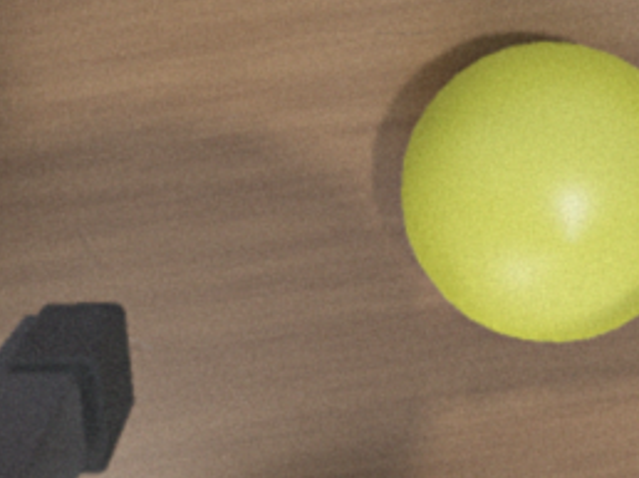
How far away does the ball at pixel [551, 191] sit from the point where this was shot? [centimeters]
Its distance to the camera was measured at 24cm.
24cm.
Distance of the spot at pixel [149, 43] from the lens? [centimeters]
29cm.
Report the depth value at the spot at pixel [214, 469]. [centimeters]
32.9cm.
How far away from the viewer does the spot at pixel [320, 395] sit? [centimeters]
32cm.
